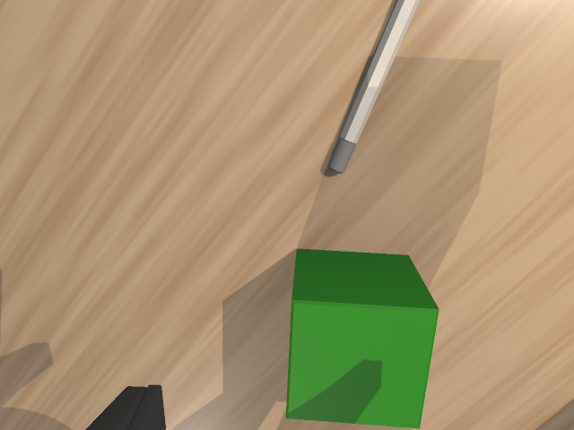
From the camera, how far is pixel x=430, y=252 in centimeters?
19
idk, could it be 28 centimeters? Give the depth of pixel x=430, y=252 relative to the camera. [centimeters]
19
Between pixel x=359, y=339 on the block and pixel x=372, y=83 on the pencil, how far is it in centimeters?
9.5
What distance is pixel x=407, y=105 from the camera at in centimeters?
17.2
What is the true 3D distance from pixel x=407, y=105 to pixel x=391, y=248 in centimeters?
6.2
